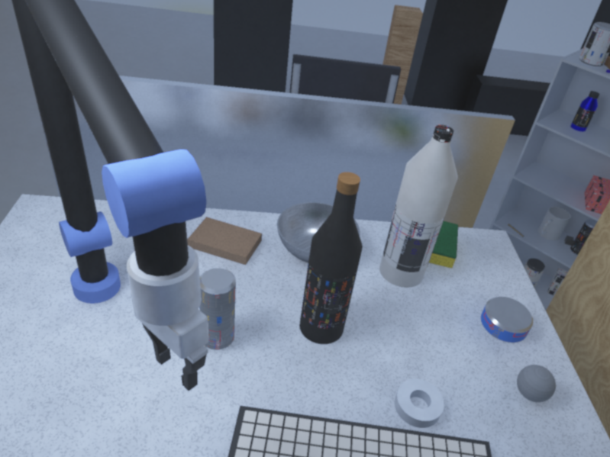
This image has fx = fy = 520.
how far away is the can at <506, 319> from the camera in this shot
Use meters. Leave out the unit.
0.88
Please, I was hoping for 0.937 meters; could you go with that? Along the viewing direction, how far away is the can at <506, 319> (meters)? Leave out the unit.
0.88
